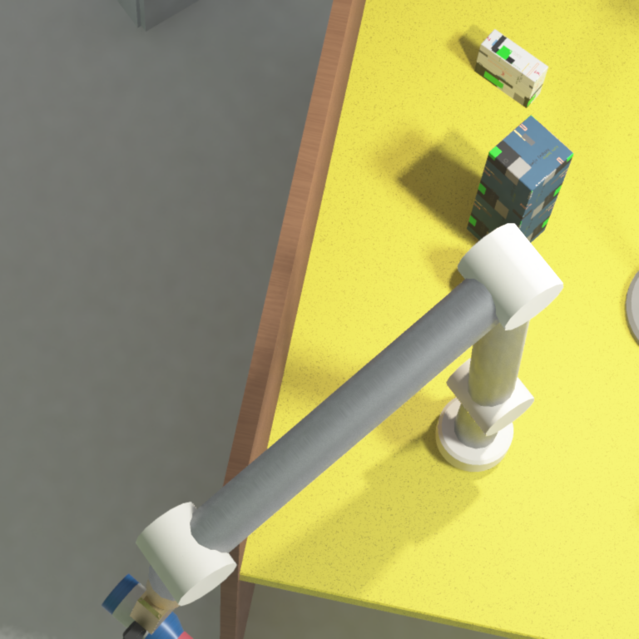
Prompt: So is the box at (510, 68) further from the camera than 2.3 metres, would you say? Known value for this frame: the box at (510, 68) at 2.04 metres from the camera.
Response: No.

